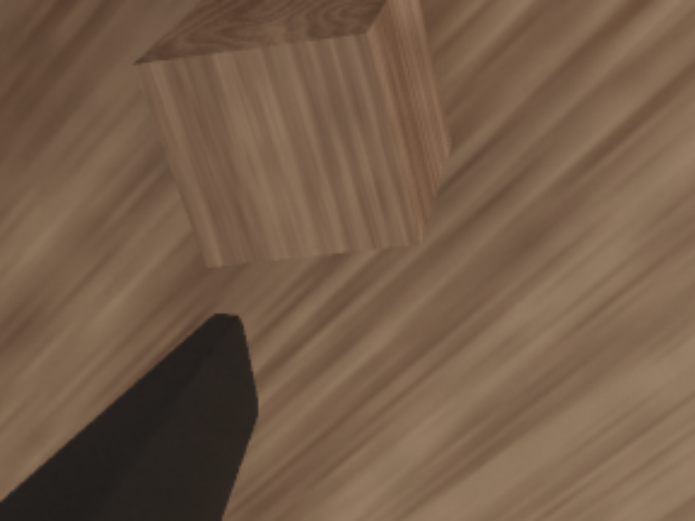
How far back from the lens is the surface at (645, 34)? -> Its depth is about 5.9 inches.
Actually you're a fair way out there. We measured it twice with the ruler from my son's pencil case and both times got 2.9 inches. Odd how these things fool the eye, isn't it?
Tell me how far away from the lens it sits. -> 2.9 inches, as you mentioned.
